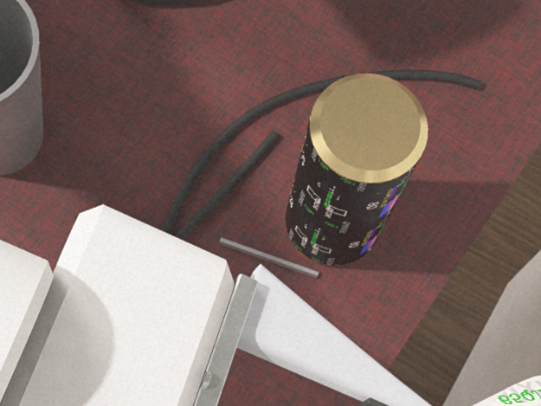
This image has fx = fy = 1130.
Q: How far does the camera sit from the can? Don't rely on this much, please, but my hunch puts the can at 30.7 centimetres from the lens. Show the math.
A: True size ≈ 5.1 cm
Edge pixels: (303, 145), (400, 193)
Size in the image = √((400 − 303)² + (193 − 145)²) = 108 px
Distance = focal length × true size / size in the image = 1130 × 5.1 / 108 = 53.4 cm
